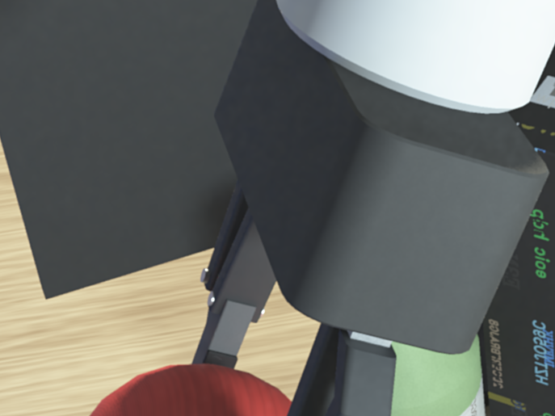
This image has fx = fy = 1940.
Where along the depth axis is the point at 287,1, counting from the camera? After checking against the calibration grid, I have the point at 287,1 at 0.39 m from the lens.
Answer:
0.39 m
